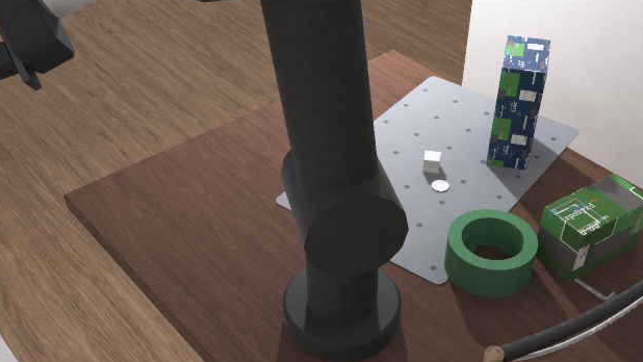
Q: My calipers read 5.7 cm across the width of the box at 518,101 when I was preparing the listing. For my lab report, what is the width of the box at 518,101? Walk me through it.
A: Real span = 5.7 cm (as stated)
So the width is 5.7 cm.
